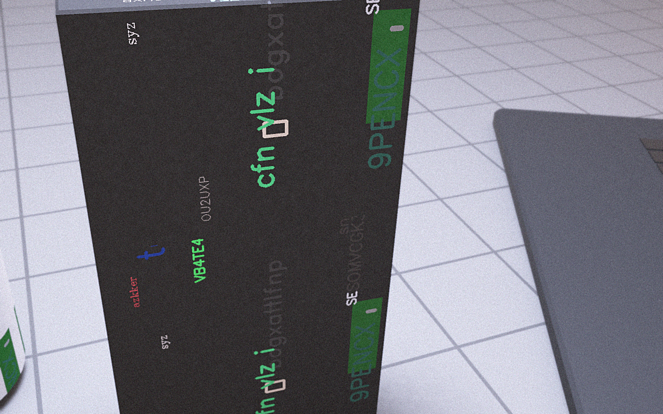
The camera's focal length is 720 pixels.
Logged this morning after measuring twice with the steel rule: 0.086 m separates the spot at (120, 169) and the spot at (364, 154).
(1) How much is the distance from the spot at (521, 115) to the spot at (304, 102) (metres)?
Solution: approx. 0.455 m
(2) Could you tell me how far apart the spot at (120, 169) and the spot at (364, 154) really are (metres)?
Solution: 0.086 m
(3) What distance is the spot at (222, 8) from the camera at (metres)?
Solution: approx. 0.219 m
